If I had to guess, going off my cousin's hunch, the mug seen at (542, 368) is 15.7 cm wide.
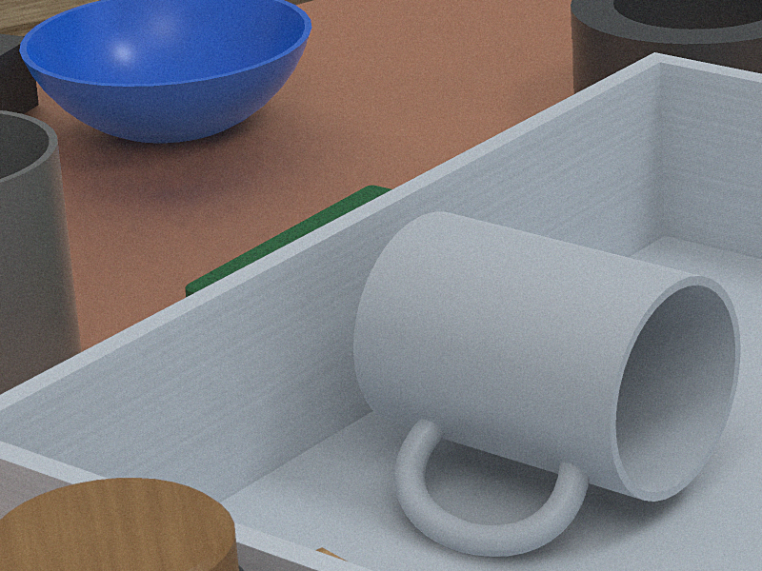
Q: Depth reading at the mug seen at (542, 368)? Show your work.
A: Real size ≈ 12.0 cm
Edge pixels: (353, 357), (715, 447)
Size in pixels = sqrt((715 - 353)^2 + (447 - 357)^2) = 373 px
Focal length ≈ 2990 px
Depth = focal length * real size / size in pixels = 2990 * 12.0 / 373 = 96.2 cm
